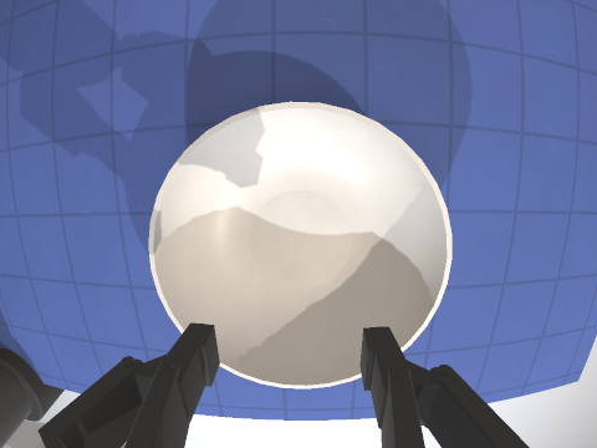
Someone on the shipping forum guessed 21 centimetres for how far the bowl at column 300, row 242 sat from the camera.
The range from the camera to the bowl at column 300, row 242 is 21.6 centimetres.
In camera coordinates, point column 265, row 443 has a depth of 106.9 centimetres.
